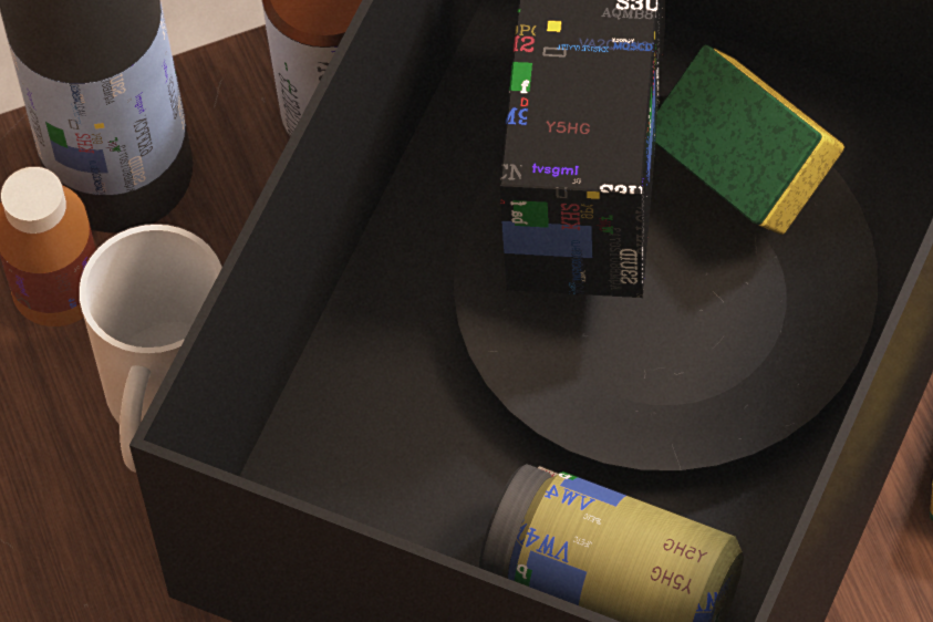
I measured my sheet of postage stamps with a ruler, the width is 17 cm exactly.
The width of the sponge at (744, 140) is 6 cm.
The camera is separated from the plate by 223 cm.
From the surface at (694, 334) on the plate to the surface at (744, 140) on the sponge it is 10 cm.
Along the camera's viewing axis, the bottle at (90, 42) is 211 cm out.
